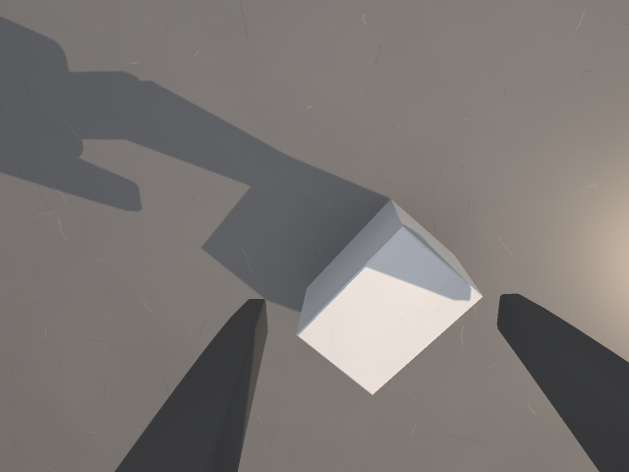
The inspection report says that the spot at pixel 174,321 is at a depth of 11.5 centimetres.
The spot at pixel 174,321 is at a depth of 11.5 centimetres.
